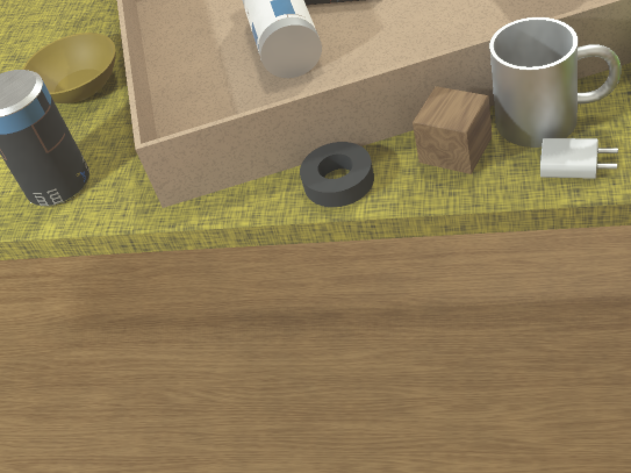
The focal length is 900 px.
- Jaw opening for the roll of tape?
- Approximately 63mm.
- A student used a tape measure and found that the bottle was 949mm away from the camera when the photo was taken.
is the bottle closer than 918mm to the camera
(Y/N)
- N.
